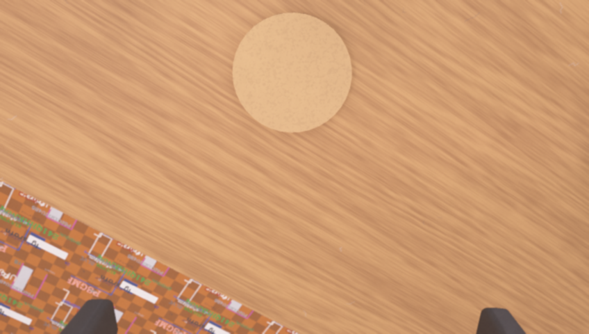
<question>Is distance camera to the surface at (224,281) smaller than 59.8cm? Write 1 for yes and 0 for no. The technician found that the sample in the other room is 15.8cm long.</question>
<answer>1.</answer>
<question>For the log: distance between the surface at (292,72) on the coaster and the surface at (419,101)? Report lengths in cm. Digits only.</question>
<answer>10.3</answer>
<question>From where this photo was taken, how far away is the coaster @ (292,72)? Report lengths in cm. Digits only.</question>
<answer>34</answer>
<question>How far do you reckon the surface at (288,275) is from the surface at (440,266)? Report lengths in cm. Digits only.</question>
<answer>14</answer>
